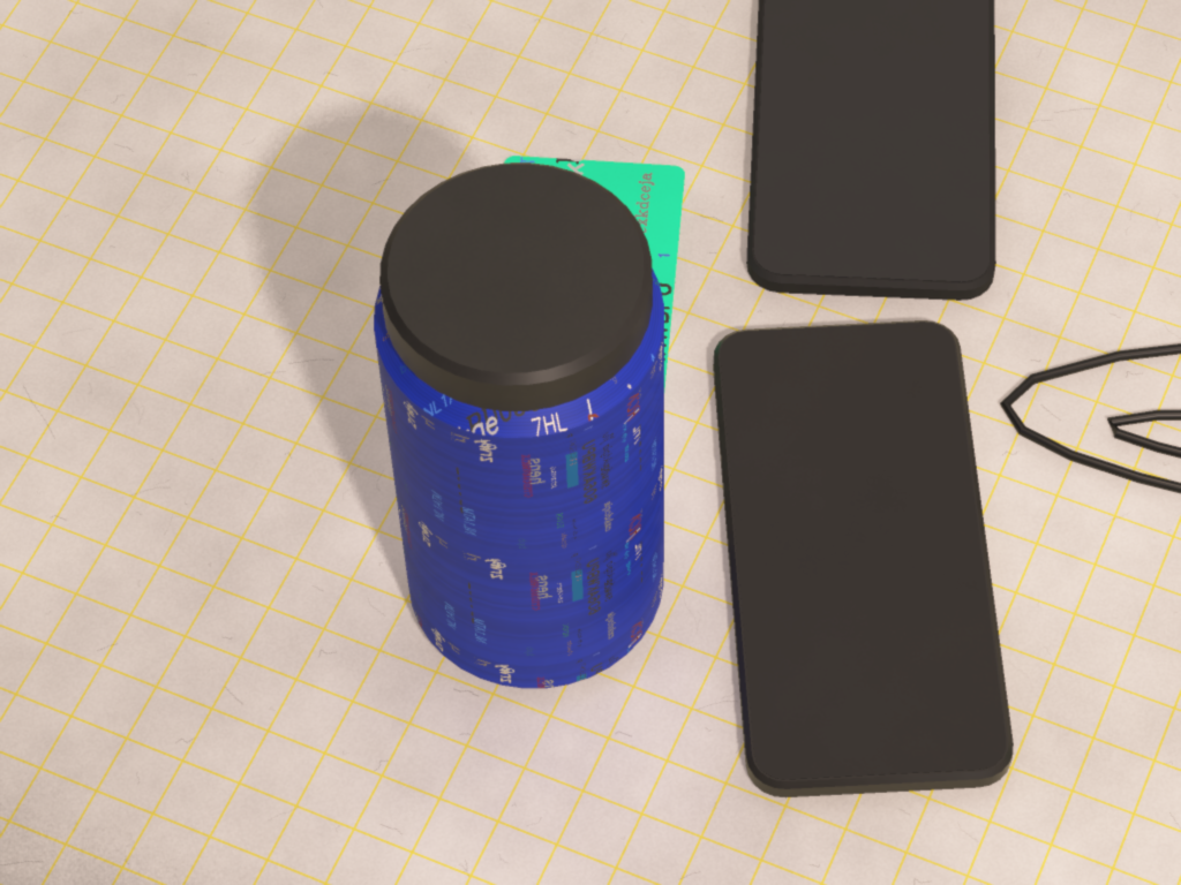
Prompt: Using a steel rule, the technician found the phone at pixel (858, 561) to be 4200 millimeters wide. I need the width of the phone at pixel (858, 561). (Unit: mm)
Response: It looks closer to 70 millimeters, so I'd double-check that 4200 millimeters.

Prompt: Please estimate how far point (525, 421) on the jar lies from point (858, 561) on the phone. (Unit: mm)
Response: 155 millimeters

